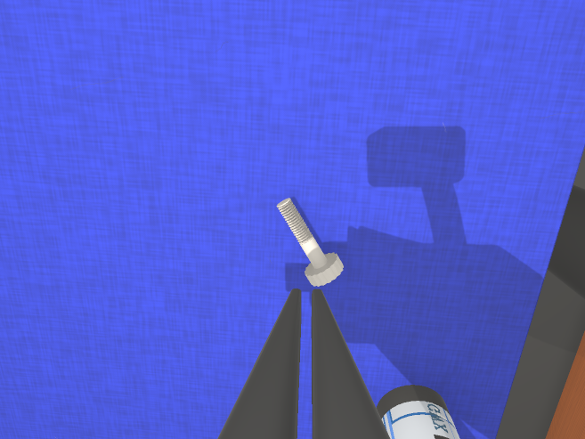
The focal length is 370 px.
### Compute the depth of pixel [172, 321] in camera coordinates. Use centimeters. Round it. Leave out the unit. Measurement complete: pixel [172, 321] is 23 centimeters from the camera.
23

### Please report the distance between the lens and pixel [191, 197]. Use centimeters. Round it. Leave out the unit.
20

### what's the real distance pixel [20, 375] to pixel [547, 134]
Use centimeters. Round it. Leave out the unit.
35

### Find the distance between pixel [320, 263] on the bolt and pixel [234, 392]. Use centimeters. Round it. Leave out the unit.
12

